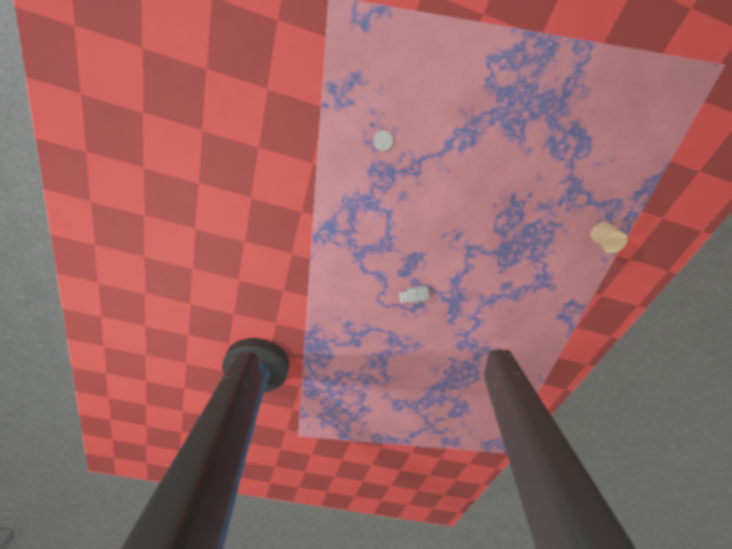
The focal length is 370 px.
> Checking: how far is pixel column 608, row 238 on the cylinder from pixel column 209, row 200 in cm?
42.7cm
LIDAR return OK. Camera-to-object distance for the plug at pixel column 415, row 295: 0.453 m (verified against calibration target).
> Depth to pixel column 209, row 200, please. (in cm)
39.8cm
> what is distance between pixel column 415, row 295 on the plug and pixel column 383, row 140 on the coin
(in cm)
18.5cm
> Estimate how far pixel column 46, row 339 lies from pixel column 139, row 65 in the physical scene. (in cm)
153.4cm
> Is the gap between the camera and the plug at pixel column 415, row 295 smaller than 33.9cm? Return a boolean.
false
